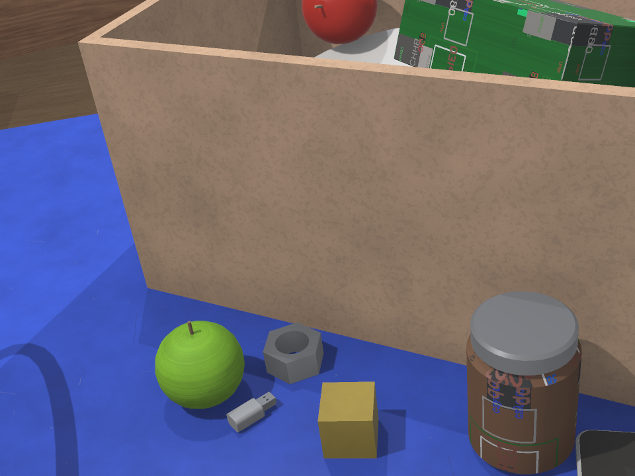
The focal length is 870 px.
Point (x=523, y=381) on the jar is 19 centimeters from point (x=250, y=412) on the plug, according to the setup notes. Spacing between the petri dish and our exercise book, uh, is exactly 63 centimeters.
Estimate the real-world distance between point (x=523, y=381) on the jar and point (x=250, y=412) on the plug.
19 centimeters.
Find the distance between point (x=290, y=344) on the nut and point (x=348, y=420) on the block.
Approx. 11.4 centimeters.
